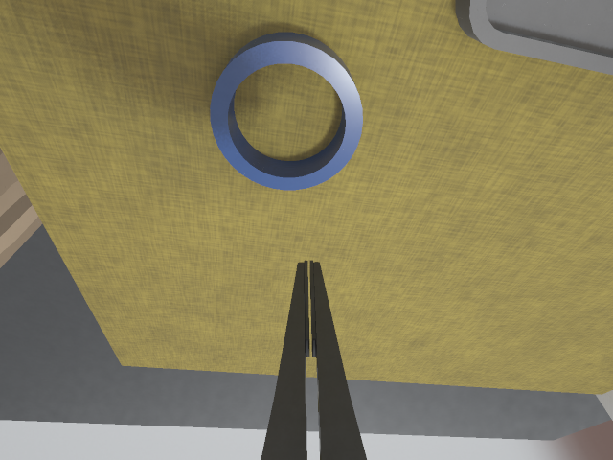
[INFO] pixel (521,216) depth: 28.1 centimetres
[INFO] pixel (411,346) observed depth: 45.5 centimetres
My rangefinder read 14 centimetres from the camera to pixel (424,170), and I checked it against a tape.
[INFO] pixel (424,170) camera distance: 14 centimetres
